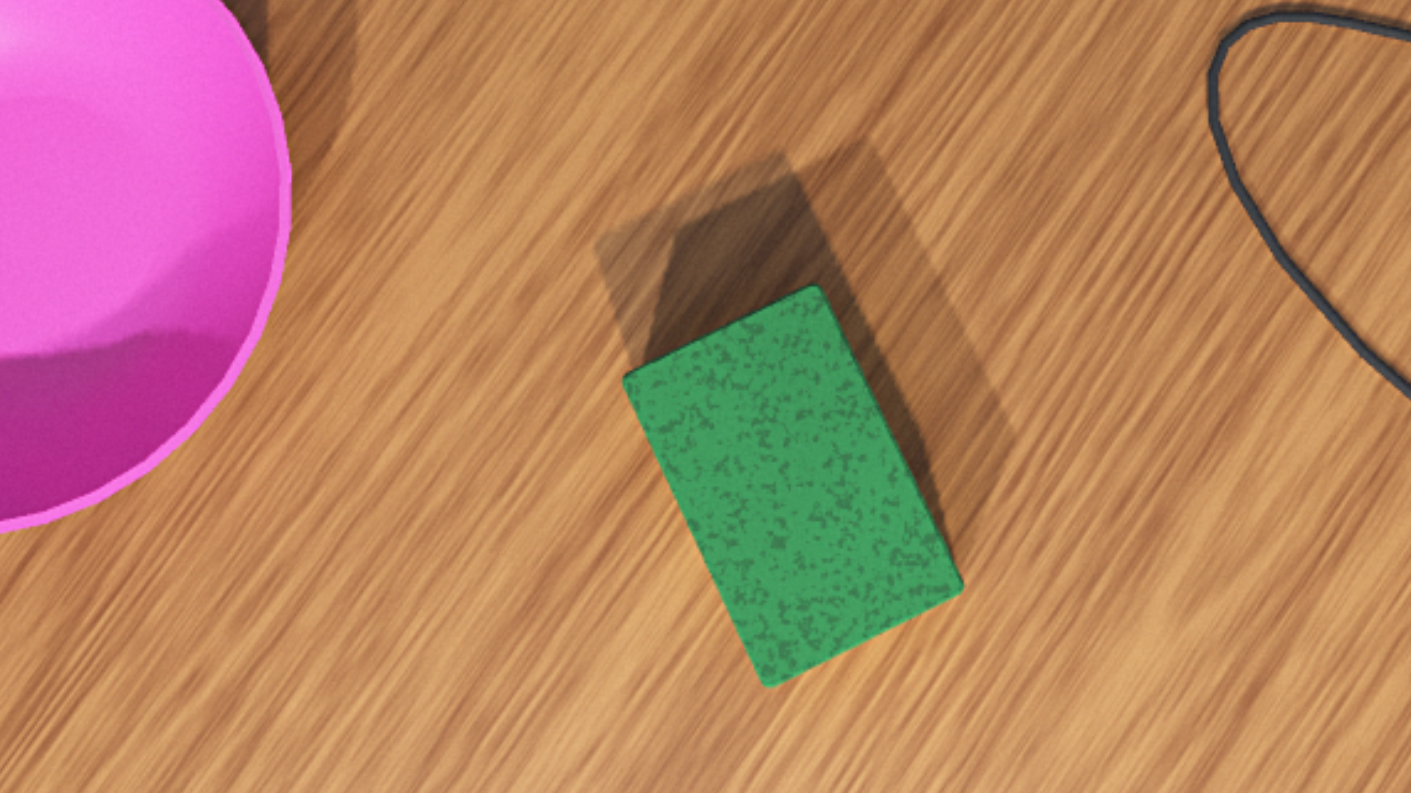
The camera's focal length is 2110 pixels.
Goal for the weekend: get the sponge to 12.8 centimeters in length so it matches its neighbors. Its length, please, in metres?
Approximately 0.092 metres
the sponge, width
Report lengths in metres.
Approximately 0.059 metres
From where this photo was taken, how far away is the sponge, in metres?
Approximately 0.566 metres
